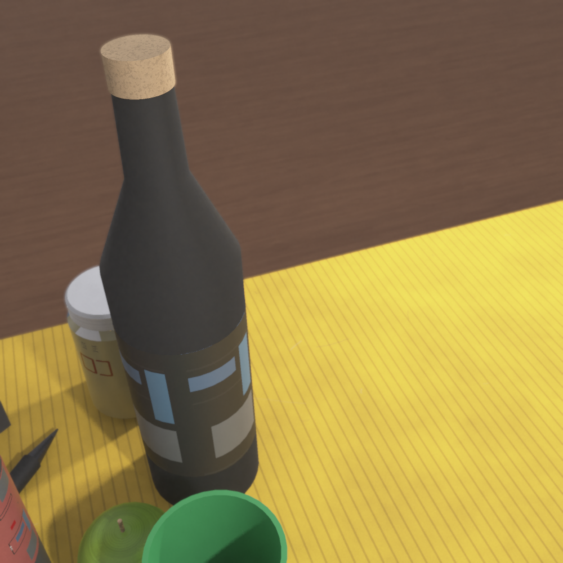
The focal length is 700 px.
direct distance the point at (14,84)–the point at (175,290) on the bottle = 2512 millimeters.
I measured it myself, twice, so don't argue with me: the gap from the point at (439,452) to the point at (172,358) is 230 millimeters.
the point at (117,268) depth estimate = 355 millimeters.
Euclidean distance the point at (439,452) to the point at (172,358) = 230 millimeters.
